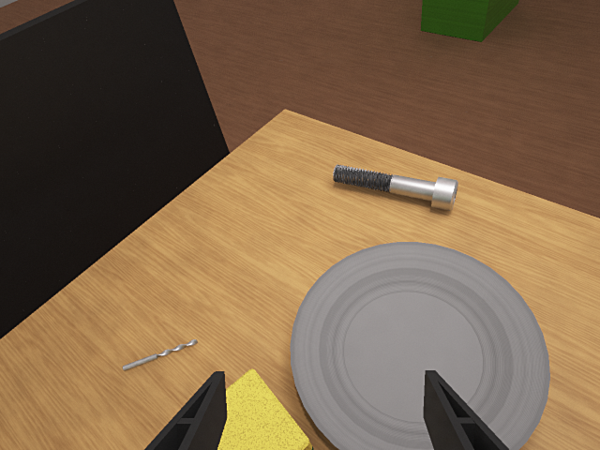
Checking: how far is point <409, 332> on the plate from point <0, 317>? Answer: Around 56.9 cm, point to point.
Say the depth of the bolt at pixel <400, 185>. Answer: About 41.1 cm from the camera.
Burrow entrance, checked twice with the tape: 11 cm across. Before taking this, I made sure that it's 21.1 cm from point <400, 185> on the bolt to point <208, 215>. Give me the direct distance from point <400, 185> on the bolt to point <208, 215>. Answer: I get 21.1 cm.
